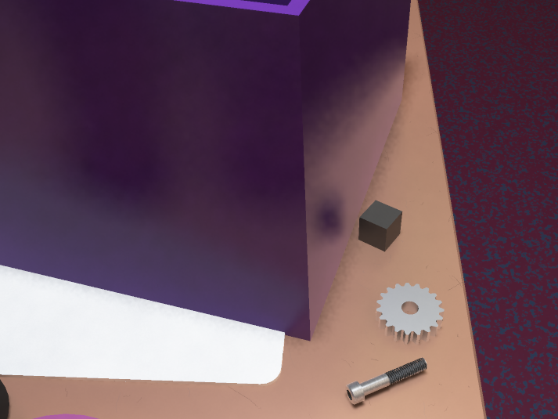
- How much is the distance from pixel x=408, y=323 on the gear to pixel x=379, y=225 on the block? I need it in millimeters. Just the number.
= 80
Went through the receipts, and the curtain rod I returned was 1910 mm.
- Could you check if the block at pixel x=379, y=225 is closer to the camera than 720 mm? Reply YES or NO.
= YES
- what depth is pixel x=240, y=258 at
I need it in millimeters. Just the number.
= 376
